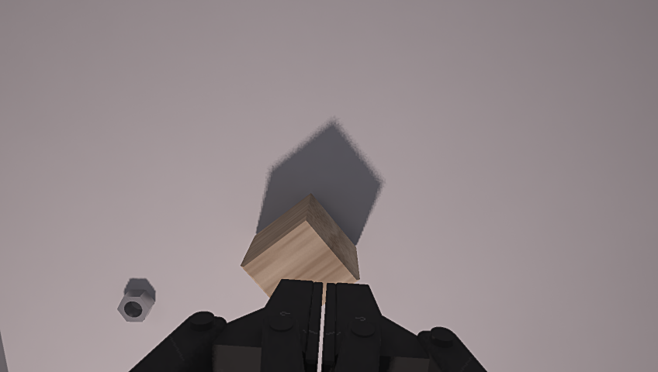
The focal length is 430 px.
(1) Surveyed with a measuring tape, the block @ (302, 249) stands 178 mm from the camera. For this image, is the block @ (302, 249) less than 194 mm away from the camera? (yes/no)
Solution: Yes
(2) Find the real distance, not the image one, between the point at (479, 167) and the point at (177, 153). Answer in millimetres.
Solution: 144 mm
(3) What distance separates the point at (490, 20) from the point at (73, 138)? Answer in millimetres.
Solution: 197 mm
